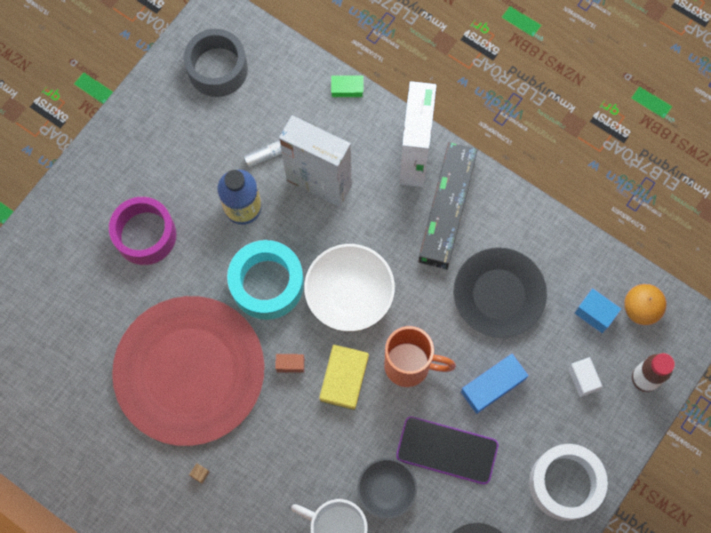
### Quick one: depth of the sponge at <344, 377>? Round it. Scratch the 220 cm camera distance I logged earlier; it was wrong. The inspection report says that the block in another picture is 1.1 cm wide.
approximately 175 cm

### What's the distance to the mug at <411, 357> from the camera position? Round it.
approximately 179 cm

